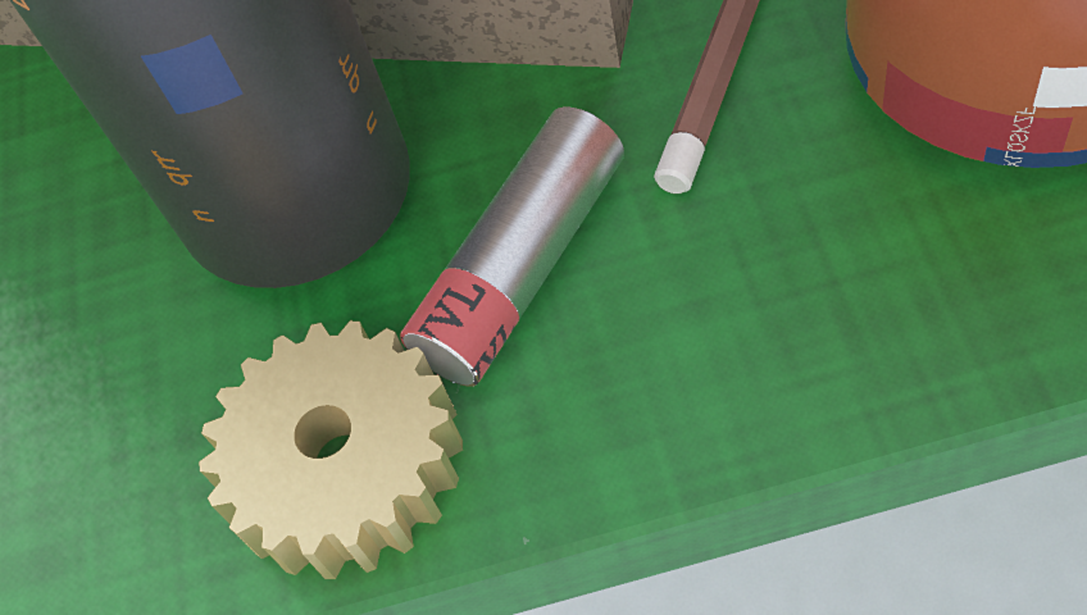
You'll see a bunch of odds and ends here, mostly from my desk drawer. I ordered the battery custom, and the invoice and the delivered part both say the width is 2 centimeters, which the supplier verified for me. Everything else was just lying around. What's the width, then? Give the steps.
True span = 2.0 cm (from the question)
No estimate is needed, so the answer is 2.0 cm.
